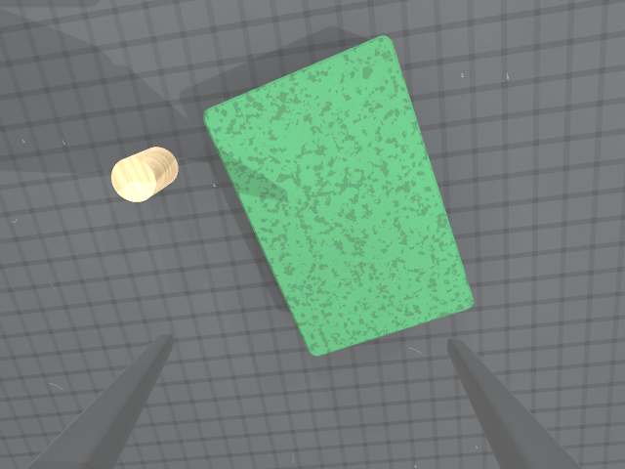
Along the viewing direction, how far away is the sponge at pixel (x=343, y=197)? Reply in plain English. 18 cm or so.
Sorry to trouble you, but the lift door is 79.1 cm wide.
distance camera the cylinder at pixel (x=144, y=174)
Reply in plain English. Approximately 18.8 cm.
